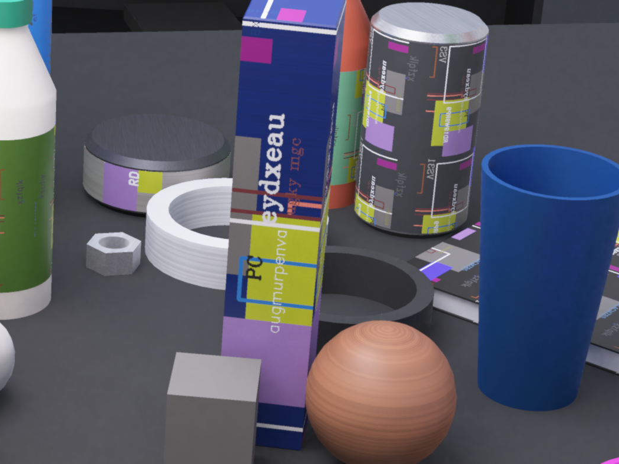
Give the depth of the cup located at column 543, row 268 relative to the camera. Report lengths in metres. 0.897 m
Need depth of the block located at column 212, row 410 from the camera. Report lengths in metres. 0.822 m
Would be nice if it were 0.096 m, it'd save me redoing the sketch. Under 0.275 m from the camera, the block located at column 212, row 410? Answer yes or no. No
